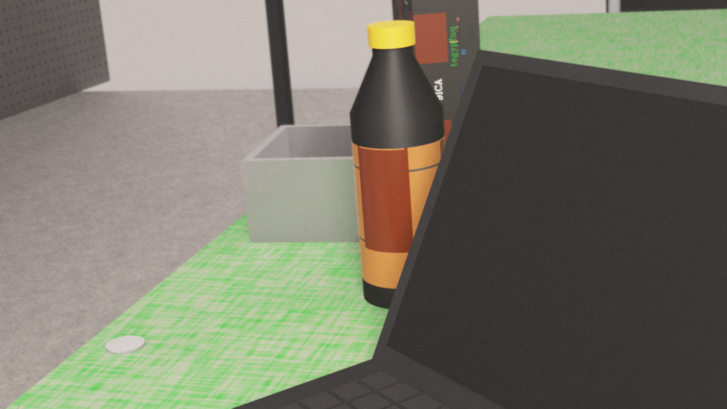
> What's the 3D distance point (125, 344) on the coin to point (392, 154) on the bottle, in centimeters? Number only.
21
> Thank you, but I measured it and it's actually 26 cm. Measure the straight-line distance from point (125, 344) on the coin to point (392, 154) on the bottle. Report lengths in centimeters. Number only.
26
